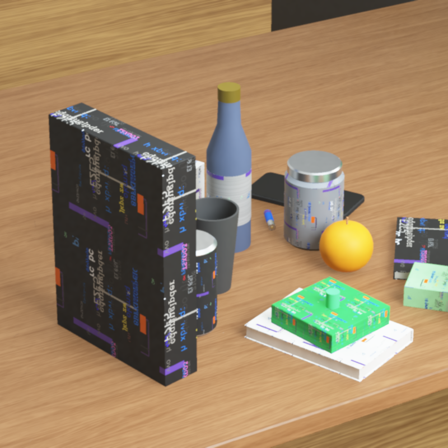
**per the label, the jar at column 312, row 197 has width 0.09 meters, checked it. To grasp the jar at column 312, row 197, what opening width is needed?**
0.09 meters

